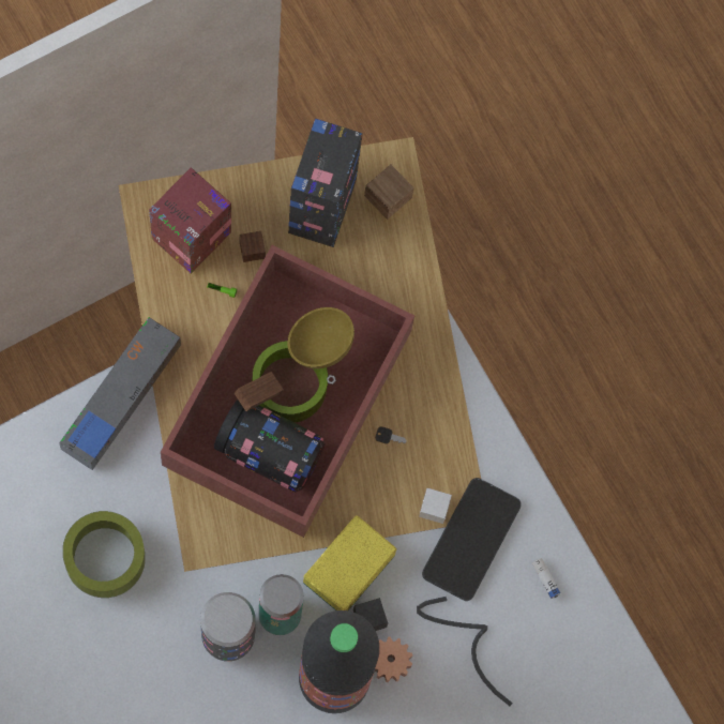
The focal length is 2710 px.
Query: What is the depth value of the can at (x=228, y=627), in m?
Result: ~3.23 metres
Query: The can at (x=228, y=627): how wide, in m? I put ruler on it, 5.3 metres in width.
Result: 5.3 metres can't be right. It looks like about 0.07 metres.
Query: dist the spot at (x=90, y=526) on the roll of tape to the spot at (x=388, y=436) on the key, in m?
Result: ~0.39 metres
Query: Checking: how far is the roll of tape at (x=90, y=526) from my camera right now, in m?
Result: ~3.35 metres
